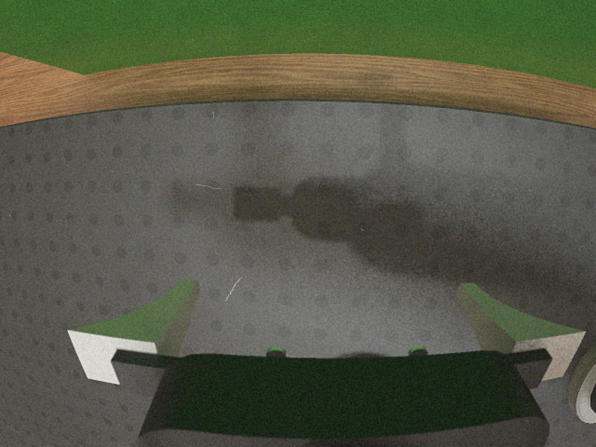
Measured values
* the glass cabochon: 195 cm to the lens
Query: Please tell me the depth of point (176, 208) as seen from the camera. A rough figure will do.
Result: ~24 cm.
